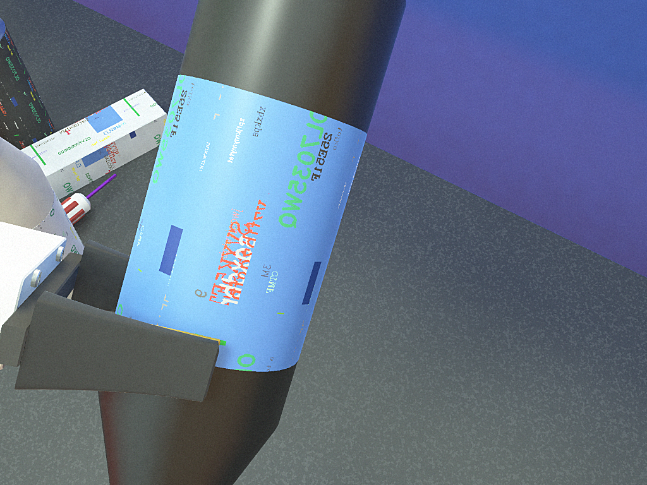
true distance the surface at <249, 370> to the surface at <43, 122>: 0.54 m
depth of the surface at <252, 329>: 0.18 m
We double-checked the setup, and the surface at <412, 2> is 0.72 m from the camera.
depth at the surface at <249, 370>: 0.2 m
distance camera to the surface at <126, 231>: 0.65 m
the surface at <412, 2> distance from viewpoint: 0.72 m
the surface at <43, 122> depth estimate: 0.69 m
